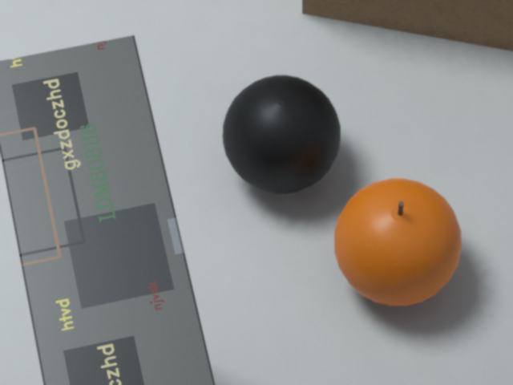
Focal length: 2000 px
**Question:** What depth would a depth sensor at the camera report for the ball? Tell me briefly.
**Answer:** Looks like 977 millimetres.

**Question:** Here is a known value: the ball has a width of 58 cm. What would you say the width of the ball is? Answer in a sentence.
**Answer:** About 58 millimetres, going by the photo. Is 58 cm a typo?

